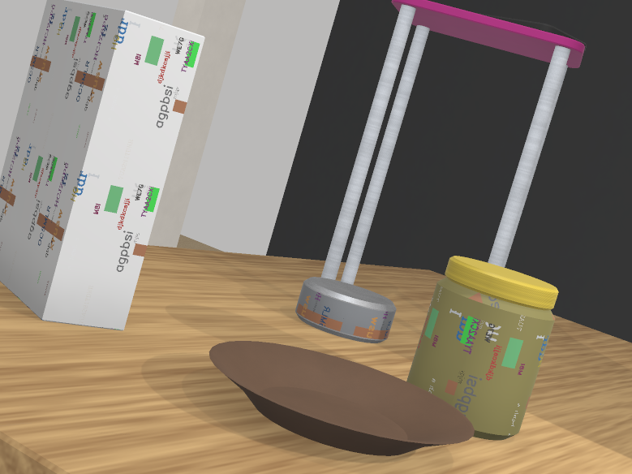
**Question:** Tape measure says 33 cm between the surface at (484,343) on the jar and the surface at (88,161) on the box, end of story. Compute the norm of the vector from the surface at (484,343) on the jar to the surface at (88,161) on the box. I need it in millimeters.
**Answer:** 330 millimeters.

